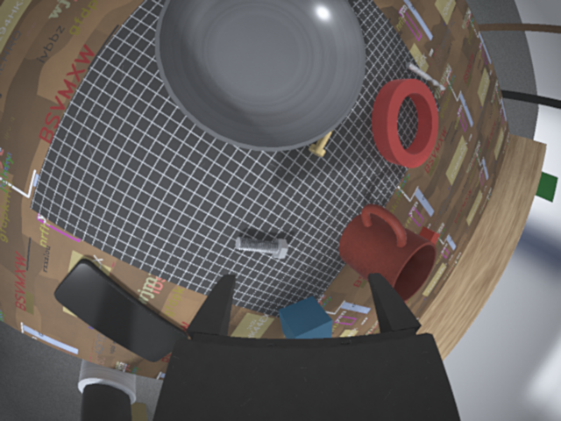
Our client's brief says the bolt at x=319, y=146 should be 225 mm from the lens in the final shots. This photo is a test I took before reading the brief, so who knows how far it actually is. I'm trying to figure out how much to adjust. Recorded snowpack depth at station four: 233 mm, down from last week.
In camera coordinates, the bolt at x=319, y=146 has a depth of 216 mm.
